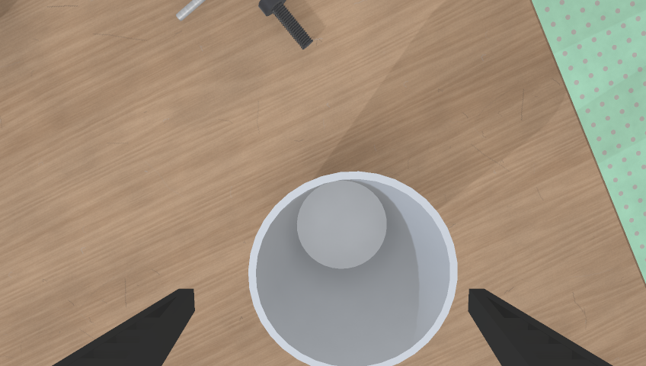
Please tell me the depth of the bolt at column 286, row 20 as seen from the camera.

0.266 m

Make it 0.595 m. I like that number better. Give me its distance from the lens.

0.266 m

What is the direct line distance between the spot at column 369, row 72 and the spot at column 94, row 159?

0.165 m

